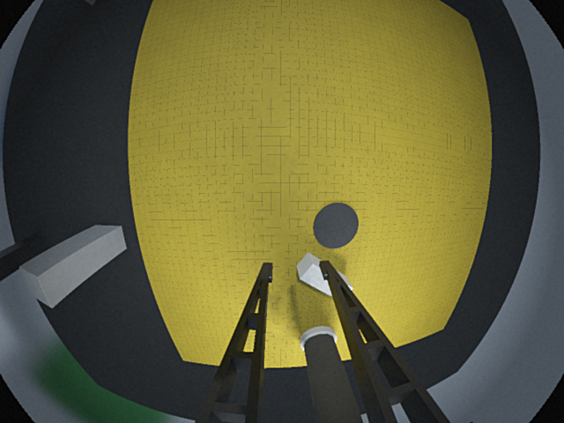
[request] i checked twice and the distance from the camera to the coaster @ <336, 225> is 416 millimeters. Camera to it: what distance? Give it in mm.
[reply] 416 millimeters
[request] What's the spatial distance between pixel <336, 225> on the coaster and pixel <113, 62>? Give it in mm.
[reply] Approx. 2238 millimeters
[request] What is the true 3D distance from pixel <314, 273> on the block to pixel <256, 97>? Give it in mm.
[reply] Approx. 365 millimeters
